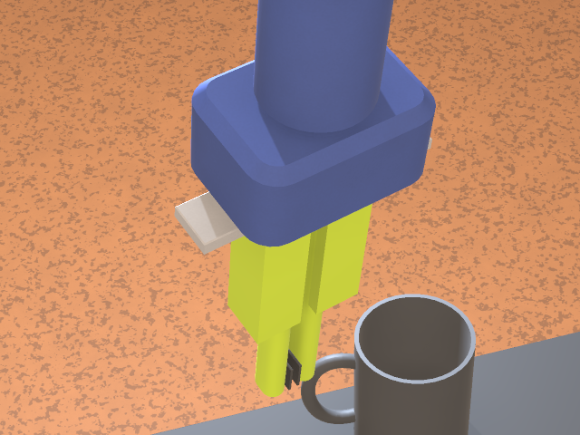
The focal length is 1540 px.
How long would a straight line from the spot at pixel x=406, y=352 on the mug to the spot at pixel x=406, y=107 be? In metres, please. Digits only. 0.593
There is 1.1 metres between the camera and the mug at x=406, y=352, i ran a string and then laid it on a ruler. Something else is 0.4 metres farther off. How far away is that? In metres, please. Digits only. 1.5
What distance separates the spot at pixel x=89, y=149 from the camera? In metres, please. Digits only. 2.289
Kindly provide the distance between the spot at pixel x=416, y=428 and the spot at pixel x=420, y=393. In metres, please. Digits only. 0.035
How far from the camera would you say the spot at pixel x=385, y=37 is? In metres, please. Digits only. 0.489
